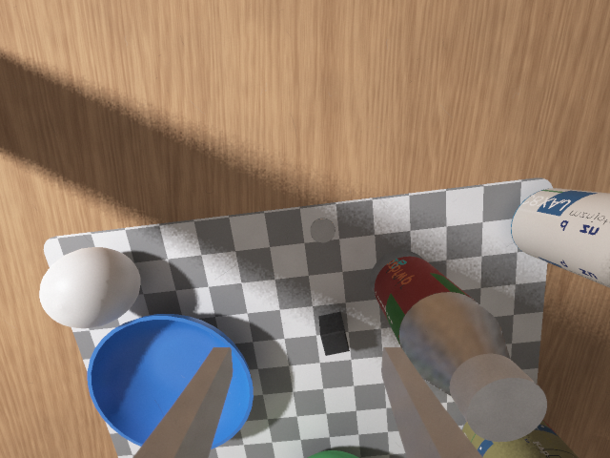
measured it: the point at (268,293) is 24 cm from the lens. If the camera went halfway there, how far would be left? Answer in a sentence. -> Going by the figure you gave, it's 12 cm.
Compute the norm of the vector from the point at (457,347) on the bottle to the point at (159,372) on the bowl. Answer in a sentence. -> As the crow flies, the point at (457,347) on the bottle to the point at (159,372) on the bowl is 25.7 cm.
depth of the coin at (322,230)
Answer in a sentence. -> The coin at (322,230) has a depth from the camera of 22.4 cm.
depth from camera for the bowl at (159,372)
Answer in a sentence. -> The range from the camera to the bowl at (159,372) is 25.5 cm.
